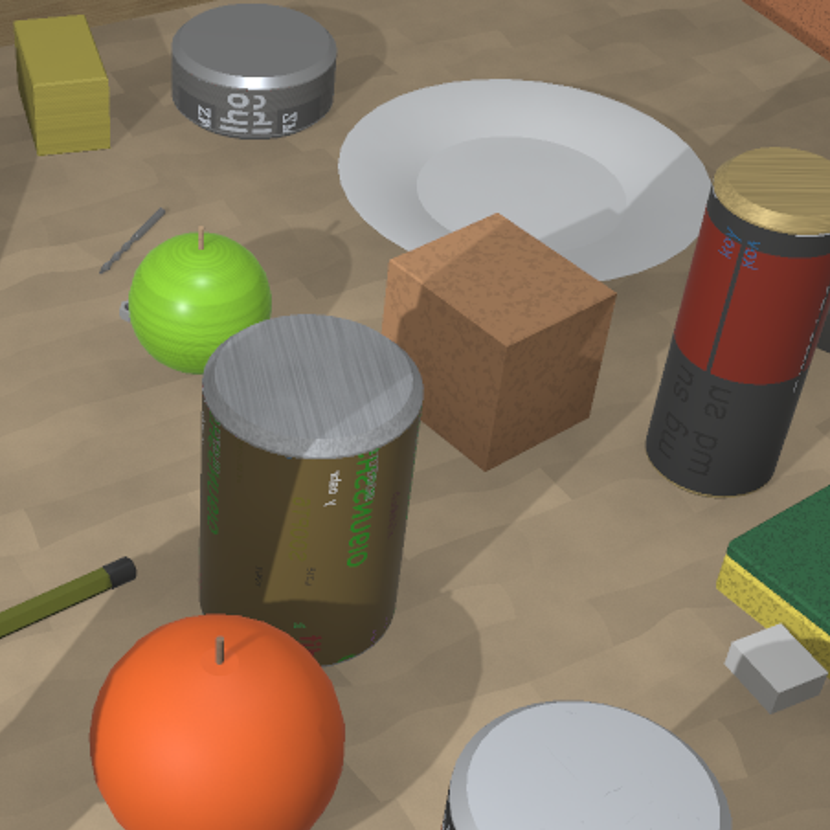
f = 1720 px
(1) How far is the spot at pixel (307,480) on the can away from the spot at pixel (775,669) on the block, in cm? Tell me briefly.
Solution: Somewhere around 19.2 centimeters.
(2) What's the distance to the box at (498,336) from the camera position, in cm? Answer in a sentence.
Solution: The box at (498,336) sits about 66 centimeters away.
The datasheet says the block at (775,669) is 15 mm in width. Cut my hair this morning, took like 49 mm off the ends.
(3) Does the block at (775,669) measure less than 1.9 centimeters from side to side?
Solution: Yes
